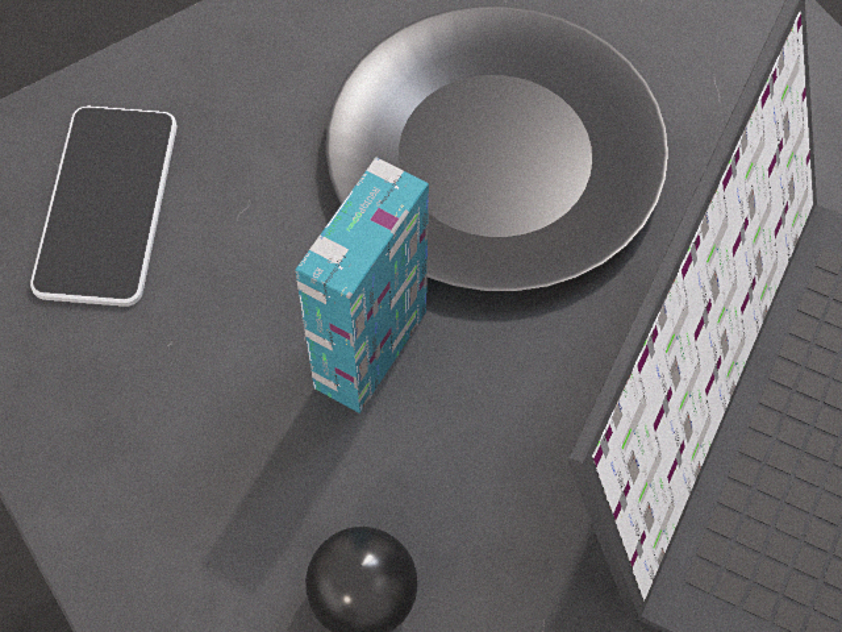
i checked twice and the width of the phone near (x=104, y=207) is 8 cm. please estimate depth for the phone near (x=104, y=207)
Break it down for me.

Real size ≈ 8.0 cm (from the question)
Opposite edges: (52, 195), (157, 216)
Apparent size = √((157 - 52)² + (216 - 195)²) = 107 px
Focal length ≈ 1340 px
Depth = focal length × real size / apparent size = 1340 × 8.0 / 107 = 100.2 cm
